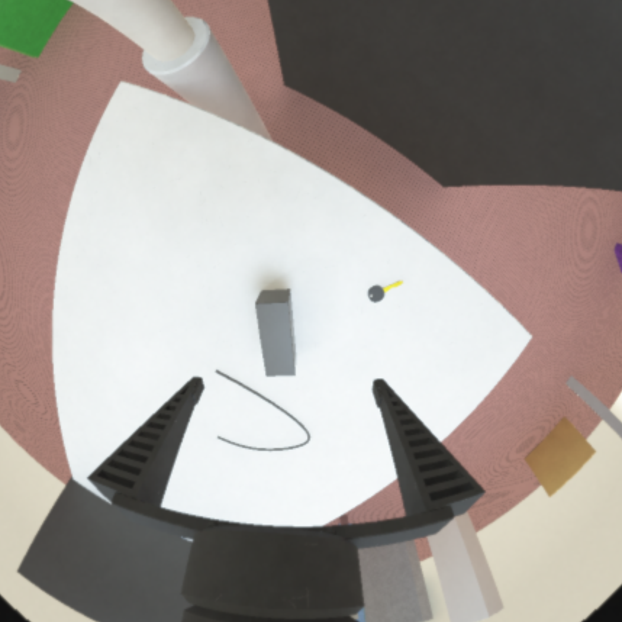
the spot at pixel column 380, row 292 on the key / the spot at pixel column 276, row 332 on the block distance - 5 inches.
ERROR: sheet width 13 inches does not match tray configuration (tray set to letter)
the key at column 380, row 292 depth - 12 inches.
